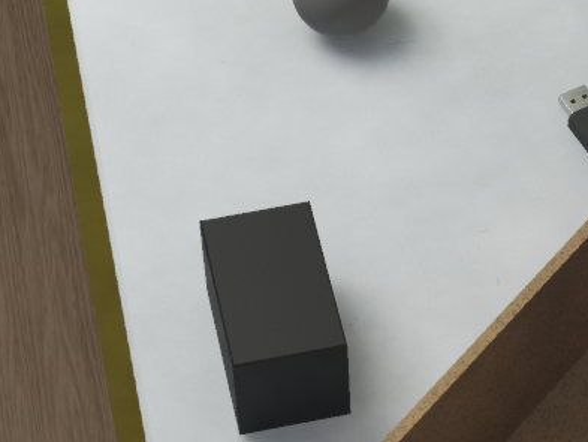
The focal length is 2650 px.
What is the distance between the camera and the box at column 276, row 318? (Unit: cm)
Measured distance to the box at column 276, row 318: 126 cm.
126 cm
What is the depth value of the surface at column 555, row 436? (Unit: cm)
127.6 cm
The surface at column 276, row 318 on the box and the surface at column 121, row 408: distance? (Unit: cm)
104.6 cm
